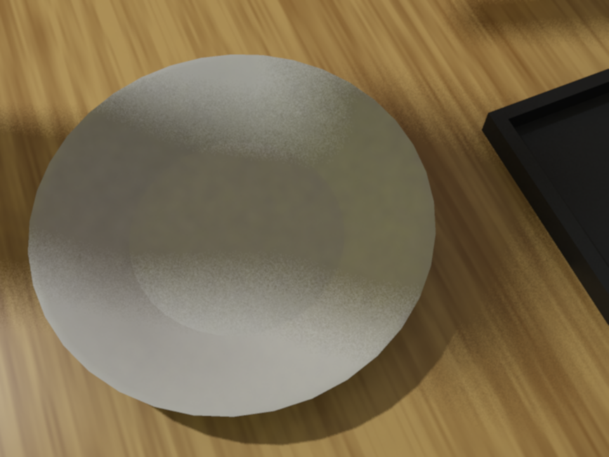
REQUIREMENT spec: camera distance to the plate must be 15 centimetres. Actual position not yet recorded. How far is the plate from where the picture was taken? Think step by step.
Real size ~ 16.2 cm
Opposite edges: (30, 264), (433, 206)
Size in pixels = sqrt((433 - 30)**2 + (264 - 206)**2) = 407 px
Focal length ~ 700 px
Distance = focal length * real size / size in pixels = 700 * 16.2 / 407 = 27.9 cm
